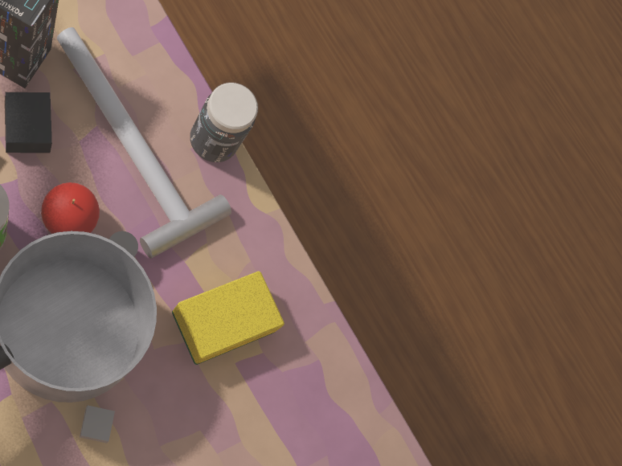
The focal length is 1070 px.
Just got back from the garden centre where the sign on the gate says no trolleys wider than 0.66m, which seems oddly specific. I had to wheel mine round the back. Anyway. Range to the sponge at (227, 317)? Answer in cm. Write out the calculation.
Real size ~ 11.1 cm
Edges: (182, 336), (272, 298)
Size in the image = sqrt((272 - 182)**2 + (336 - 298)**2) = 98 px
Depth = focal length * real size / size in the image = 1070 * 11.1 / 98 = 121.2 cm
